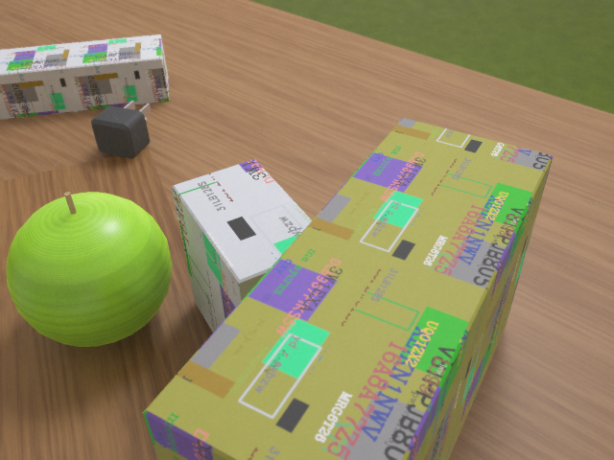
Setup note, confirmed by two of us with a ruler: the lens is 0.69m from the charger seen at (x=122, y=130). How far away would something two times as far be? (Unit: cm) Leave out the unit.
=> 138
